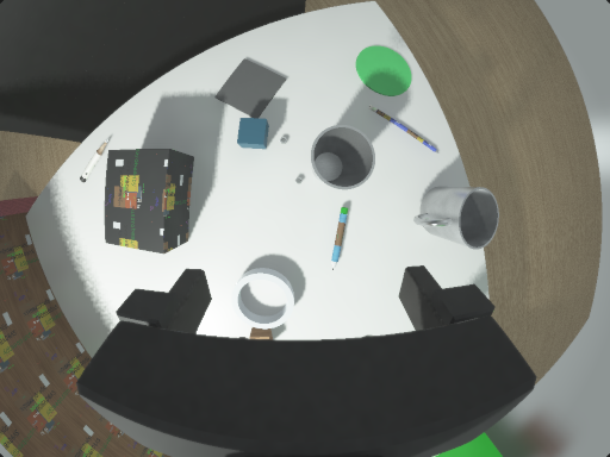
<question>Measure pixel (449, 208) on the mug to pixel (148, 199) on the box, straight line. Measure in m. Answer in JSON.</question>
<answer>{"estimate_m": 0.391}</answer>
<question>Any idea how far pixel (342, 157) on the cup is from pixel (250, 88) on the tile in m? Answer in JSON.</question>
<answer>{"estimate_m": 0.174}</answer>
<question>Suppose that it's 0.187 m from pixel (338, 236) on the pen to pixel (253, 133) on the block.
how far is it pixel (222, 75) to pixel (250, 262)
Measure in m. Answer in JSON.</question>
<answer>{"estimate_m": 0.3}</answer>
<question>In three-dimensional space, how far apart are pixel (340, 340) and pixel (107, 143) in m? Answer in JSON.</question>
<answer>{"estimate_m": 0.476}</answer>
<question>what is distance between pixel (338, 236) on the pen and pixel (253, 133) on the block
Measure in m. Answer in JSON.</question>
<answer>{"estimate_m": 0.187}</answer>
